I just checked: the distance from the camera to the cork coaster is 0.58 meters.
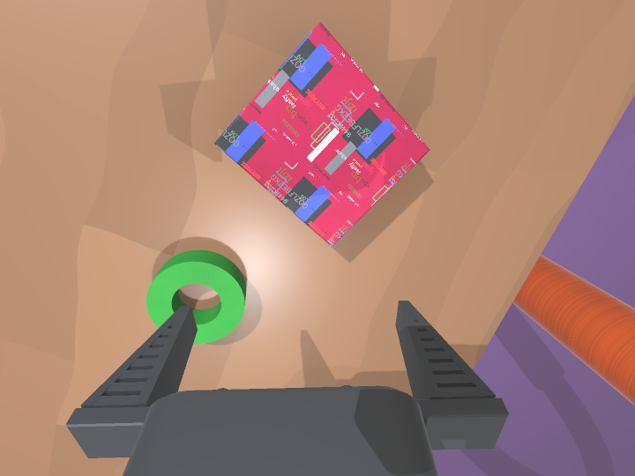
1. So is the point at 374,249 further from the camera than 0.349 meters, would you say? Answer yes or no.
No.
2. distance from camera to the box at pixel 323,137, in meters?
0.199 meters, roughly.
